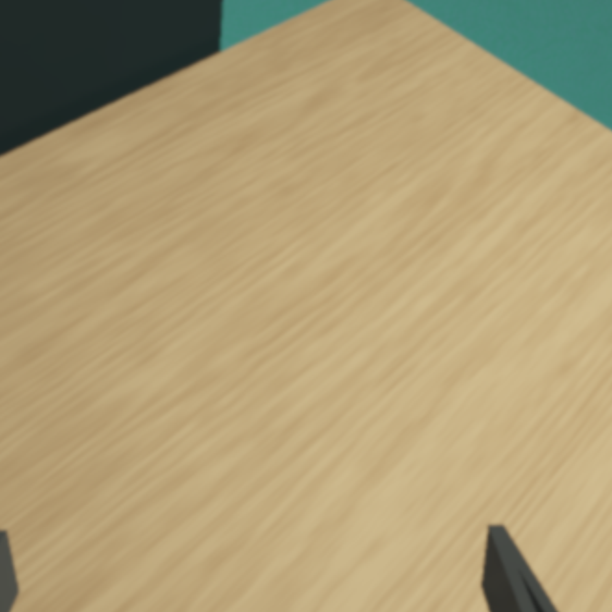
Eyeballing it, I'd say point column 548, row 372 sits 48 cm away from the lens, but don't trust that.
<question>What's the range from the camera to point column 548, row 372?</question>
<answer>47.3 cm from the camera.</answer>
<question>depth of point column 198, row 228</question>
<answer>Point column 198, row 228 sits about 50 cm away.</answer>
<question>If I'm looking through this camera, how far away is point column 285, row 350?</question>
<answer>45.3 cm.</answer>
